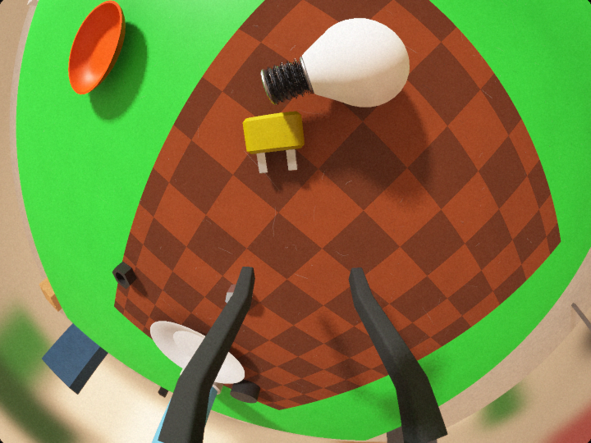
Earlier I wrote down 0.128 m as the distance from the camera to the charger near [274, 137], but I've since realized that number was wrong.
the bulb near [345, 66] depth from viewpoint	0.093 m
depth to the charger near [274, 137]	0.145 m
